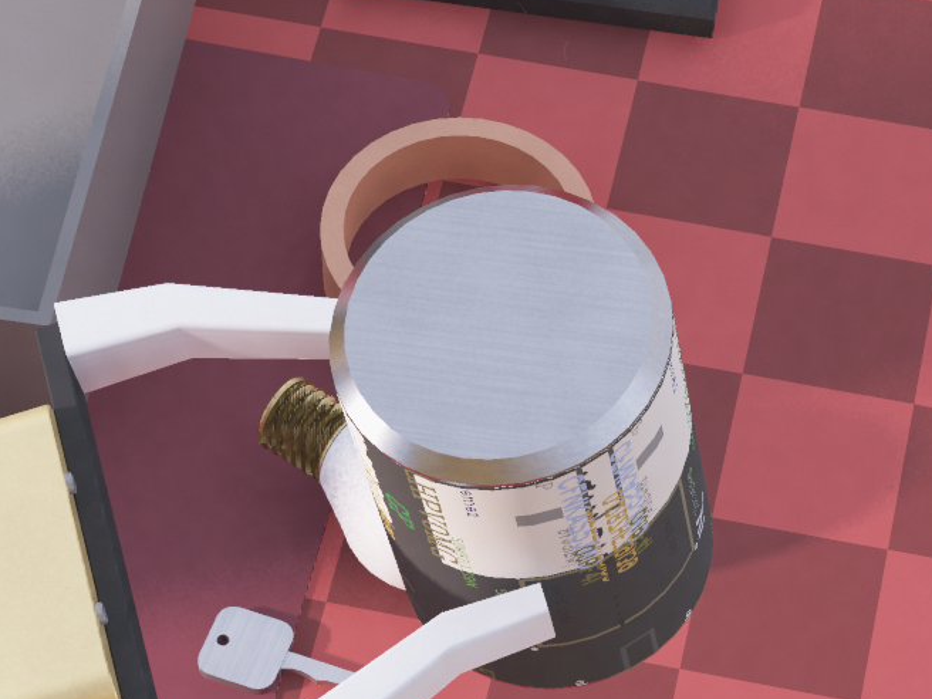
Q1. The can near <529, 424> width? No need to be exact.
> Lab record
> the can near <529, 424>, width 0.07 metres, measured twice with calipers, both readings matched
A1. 0.07 metres

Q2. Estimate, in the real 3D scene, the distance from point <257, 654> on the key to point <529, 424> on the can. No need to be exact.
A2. 0.39 metres

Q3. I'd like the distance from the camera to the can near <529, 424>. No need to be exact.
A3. 0.76 metres

